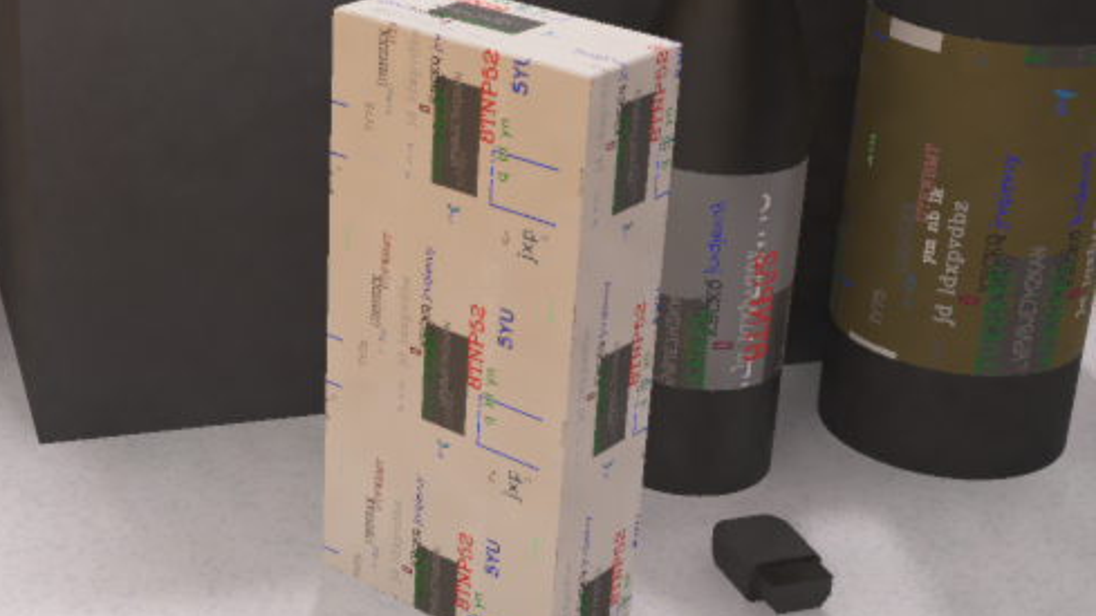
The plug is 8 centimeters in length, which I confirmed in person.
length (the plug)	8 centimeters.
